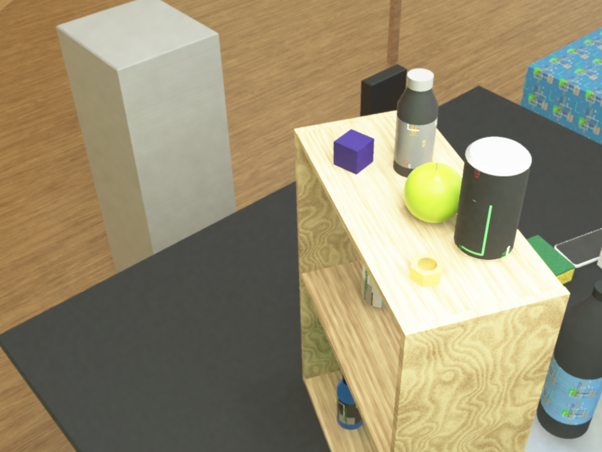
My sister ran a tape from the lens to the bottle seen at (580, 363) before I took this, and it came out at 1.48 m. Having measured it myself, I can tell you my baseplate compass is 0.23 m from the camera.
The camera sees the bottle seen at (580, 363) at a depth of 1.48 m.
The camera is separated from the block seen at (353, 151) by 1.19 m.
